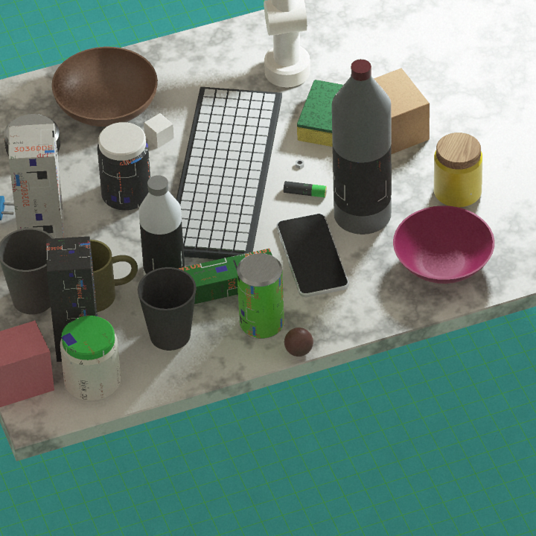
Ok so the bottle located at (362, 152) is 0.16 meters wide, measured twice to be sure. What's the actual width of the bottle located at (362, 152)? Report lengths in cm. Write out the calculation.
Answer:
True size ≈ 16.0 cm (given)
No estimate is needed, so the answer is 16.0 cm.
